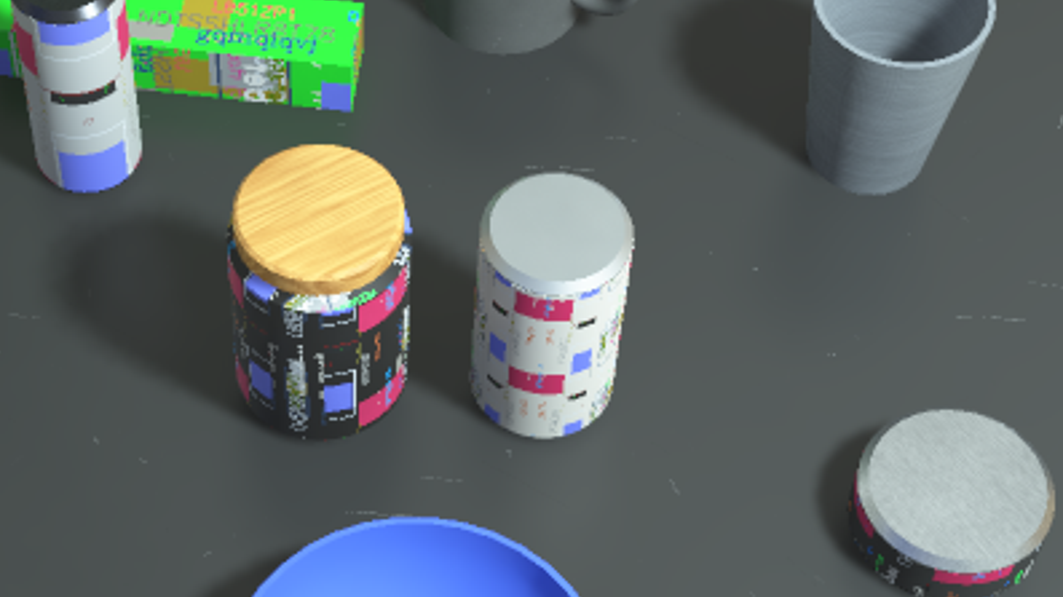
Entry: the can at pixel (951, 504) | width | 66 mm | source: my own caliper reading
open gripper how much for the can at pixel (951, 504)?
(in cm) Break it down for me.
Physical size = 6.6 cm, as given
So the width is 6.6 cm.
